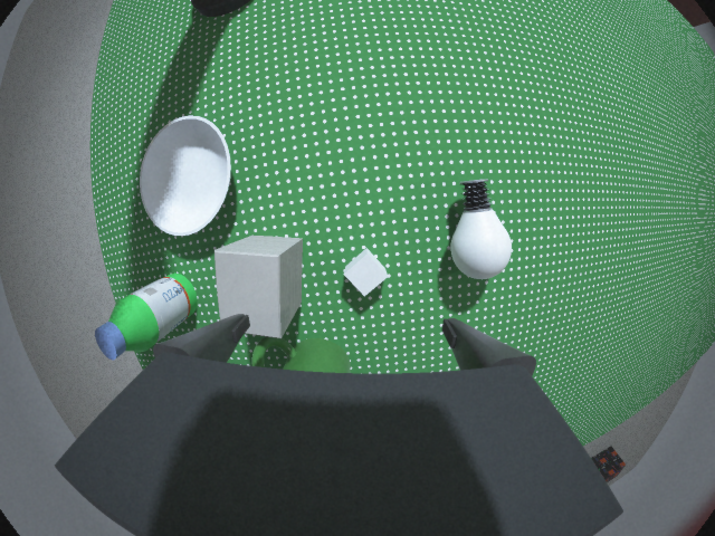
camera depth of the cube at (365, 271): 0.223 m
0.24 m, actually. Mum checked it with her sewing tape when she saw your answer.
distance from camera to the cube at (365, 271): 0.24 m
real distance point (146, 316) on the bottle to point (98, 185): 0.244 m
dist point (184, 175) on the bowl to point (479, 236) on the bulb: 0.303 m
